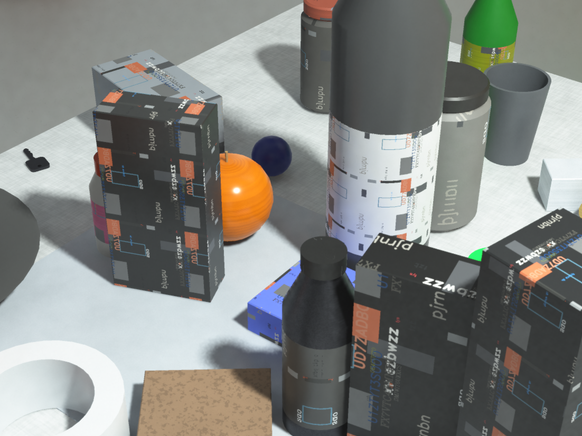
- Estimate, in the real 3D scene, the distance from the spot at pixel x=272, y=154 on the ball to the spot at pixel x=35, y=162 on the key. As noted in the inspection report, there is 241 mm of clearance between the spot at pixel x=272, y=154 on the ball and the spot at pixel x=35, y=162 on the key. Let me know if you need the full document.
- Straight line: 241 mm.
